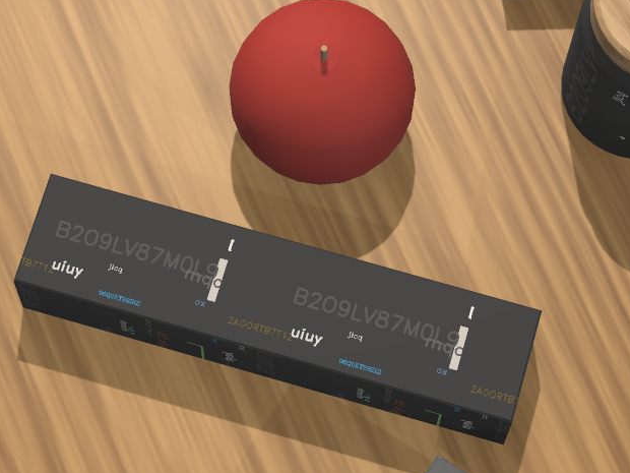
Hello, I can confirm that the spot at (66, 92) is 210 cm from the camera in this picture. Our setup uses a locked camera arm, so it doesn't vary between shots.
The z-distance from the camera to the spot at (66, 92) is 210 cm.
